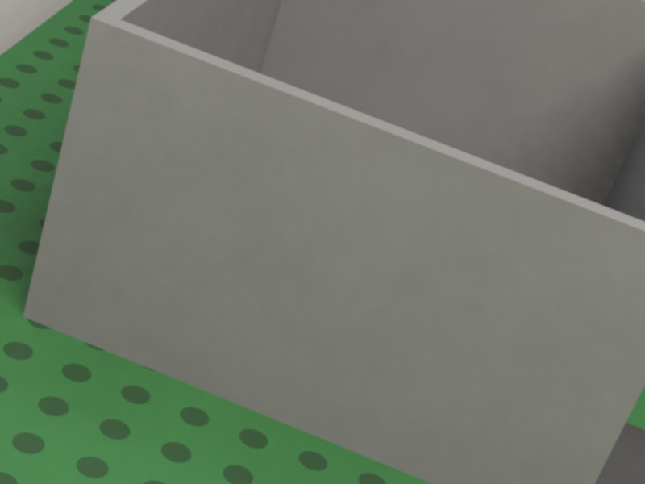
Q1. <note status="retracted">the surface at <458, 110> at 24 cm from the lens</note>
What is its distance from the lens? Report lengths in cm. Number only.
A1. 100.6

